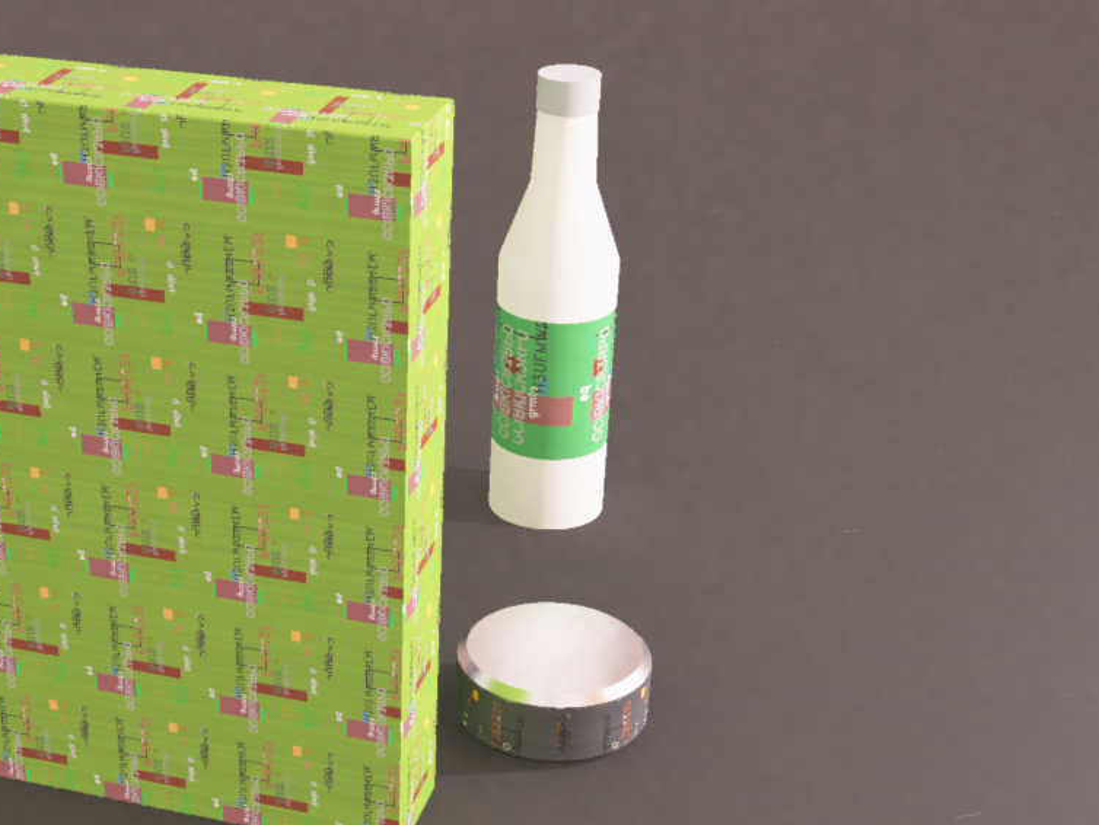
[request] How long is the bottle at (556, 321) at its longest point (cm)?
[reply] 23.6 centimetres
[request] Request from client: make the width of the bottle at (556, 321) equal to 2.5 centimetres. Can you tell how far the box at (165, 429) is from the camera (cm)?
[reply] 75.9 centimetres
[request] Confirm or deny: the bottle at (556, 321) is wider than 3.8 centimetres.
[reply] yes
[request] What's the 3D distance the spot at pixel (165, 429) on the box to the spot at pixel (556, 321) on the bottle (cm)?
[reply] 31 centimetres
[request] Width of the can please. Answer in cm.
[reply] 8.2 centimetres
